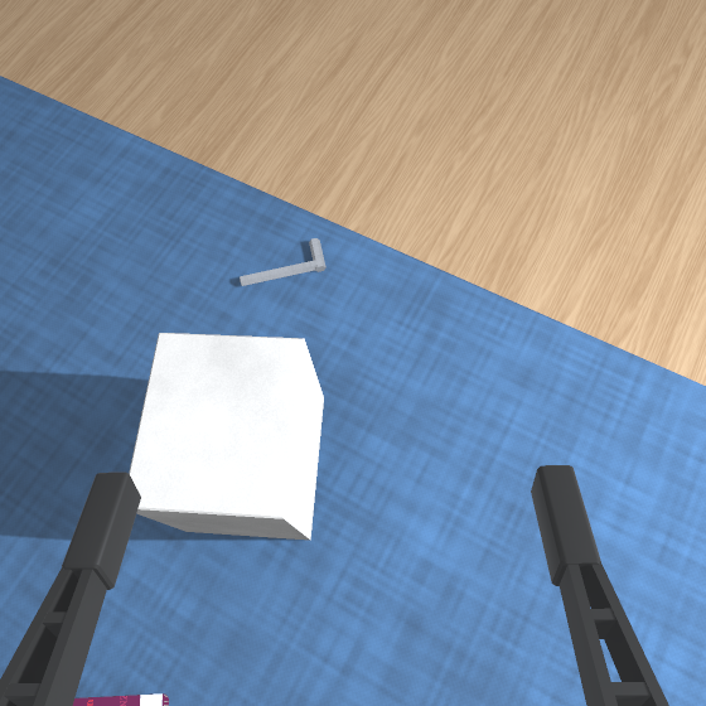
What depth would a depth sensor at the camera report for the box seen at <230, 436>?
25.8 cm
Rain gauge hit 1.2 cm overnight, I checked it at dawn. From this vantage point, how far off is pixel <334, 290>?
38.1 cm
